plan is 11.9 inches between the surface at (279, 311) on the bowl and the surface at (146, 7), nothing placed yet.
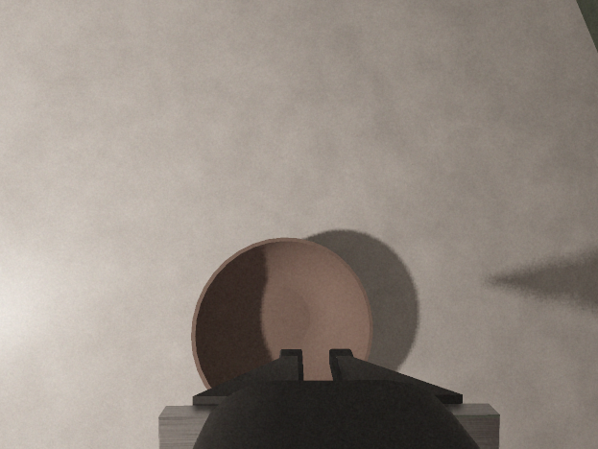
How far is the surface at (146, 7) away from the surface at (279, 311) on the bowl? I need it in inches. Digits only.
12.9
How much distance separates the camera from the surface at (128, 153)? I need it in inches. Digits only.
11.3
